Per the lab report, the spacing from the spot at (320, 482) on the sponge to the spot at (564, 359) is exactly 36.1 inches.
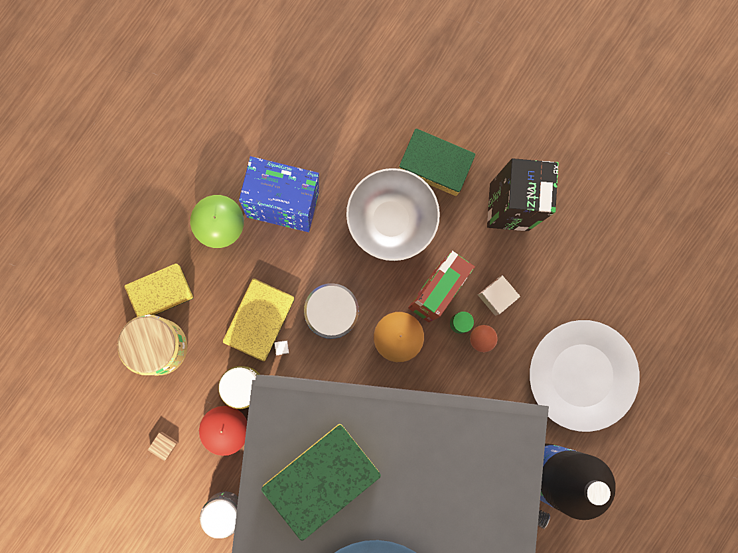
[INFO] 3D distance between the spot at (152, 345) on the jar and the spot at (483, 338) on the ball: 26.4 inches.
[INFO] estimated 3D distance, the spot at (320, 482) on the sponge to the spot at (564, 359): 36.1 inches.
